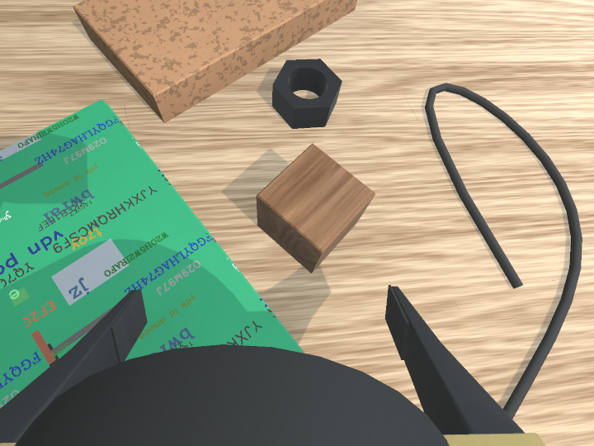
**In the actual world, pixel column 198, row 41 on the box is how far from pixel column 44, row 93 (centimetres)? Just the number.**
8.7

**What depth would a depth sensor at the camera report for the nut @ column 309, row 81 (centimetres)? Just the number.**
20.1

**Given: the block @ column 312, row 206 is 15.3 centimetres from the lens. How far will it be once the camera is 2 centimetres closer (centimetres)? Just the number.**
13.3

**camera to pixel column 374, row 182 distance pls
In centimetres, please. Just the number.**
20.3

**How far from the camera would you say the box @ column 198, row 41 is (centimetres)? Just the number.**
20

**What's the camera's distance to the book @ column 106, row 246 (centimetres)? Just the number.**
15.2

